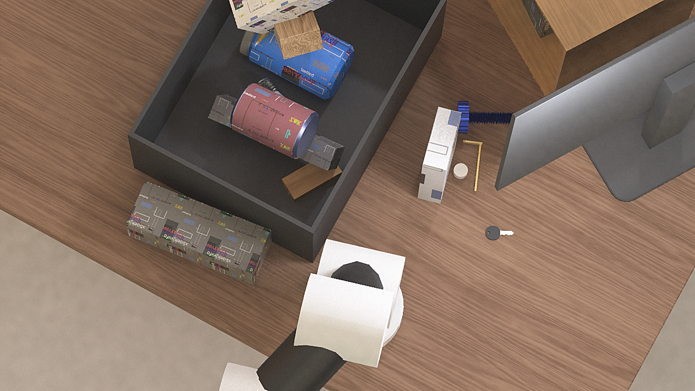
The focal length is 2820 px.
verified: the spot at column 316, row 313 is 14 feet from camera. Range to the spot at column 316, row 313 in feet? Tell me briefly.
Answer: The camera is separated from the spot at column 316, row 313 by 14 feet.
